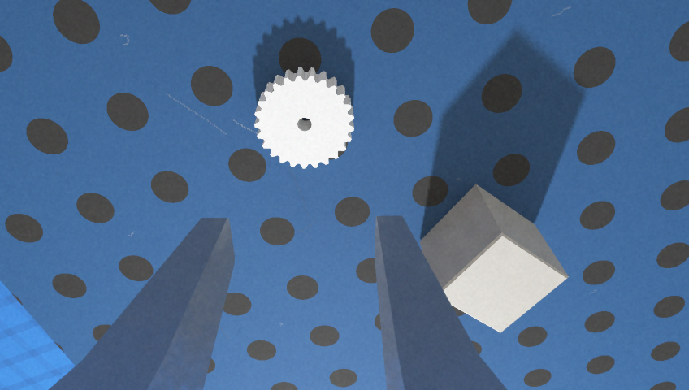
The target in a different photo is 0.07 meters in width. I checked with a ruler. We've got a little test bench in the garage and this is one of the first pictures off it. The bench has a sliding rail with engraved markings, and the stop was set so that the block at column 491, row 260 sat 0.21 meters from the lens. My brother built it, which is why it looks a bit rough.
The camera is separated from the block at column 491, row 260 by 0.21 meters.
